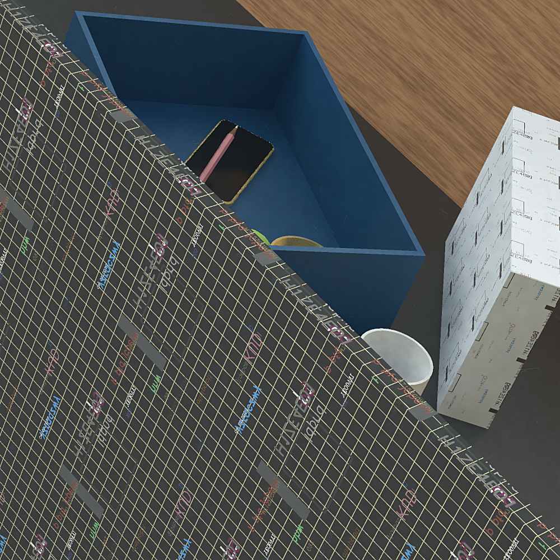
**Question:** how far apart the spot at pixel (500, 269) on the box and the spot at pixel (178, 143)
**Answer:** 0.48 meters

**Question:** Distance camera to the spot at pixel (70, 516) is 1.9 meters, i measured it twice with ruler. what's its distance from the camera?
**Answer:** 1.9 meters

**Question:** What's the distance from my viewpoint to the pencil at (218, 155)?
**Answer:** 2.66 meters

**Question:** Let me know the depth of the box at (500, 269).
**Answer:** 2.43 meters

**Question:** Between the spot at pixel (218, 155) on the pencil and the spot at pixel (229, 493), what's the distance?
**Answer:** 0.95 meters

